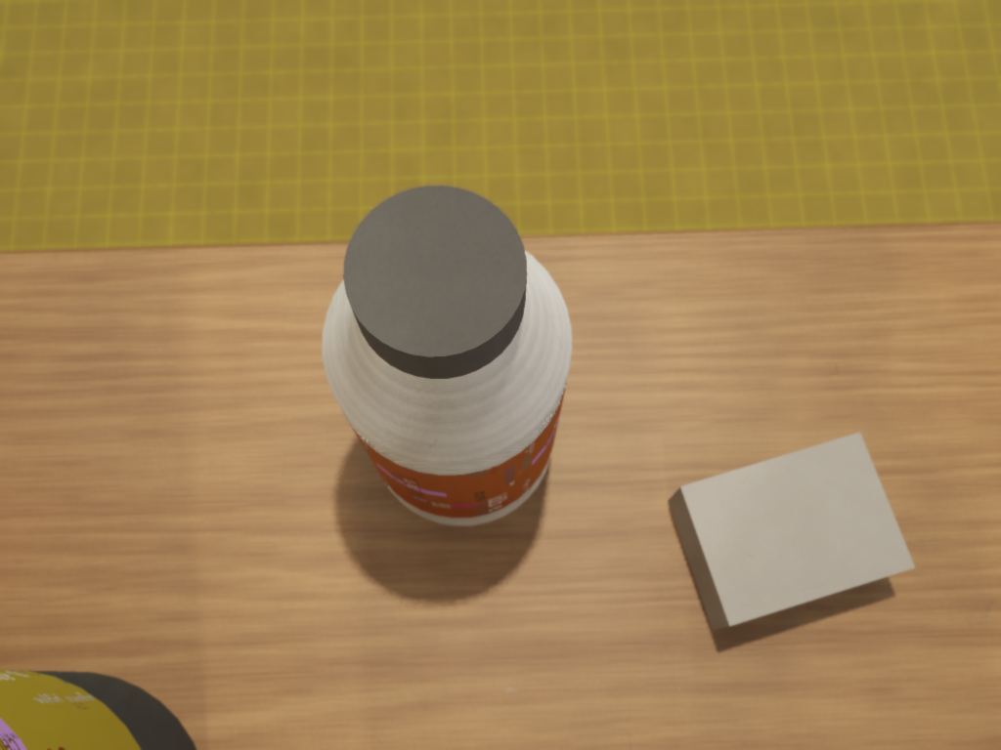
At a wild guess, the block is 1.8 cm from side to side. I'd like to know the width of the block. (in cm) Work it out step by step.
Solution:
Depth ≈ 26.3 cm
Edge pixels: (767, 460), (812, 599)
Span in pixels = √((812 - 767)² + (599 - 460)²) = 146 px
Focal length ≈ 1060 px
Actual span = depth · span in pixels / focal length = 26.3 · 146 / 1060 = 3.6 cm
